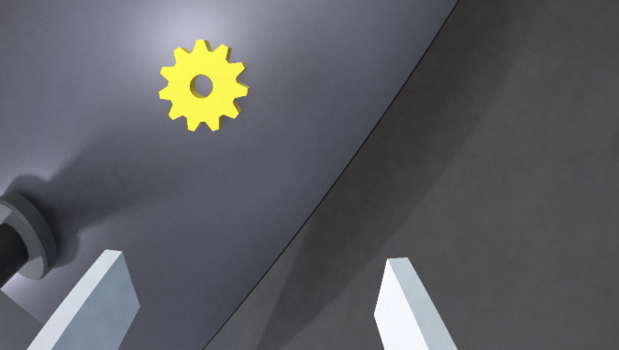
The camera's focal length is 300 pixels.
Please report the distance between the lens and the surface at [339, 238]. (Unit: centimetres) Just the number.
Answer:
36.8
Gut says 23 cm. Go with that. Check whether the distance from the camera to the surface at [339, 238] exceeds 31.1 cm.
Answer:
Yes
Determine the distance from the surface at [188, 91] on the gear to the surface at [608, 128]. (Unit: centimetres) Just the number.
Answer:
24.7
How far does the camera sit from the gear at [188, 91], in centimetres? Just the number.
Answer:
15.7
